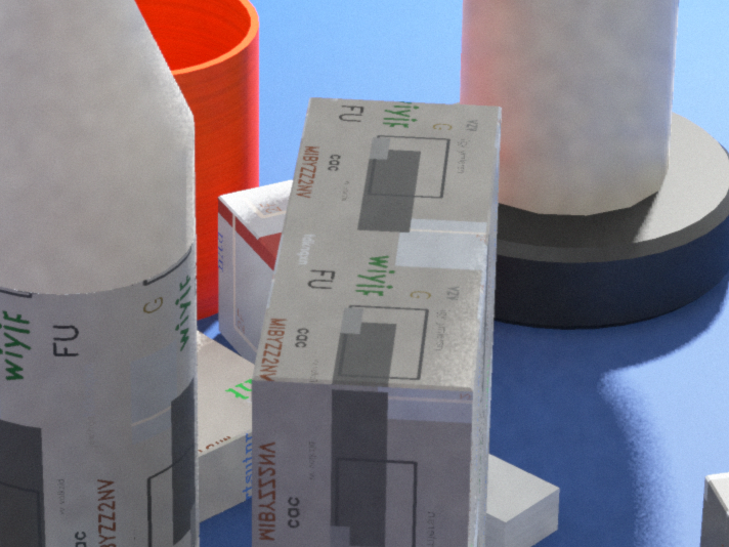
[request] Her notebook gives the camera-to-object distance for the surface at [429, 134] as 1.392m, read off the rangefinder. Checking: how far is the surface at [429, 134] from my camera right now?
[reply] 1.392m
